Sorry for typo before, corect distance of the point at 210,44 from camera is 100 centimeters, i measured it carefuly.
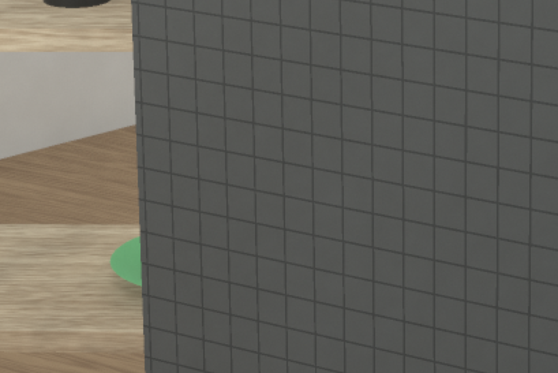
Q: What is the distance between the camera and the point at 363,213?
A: roughly 98.1 centimeters
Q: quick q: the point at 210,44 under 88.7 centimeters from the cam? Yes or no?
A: no
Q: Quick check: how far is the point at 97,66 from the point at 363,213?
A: roughly 414.7 centimeters
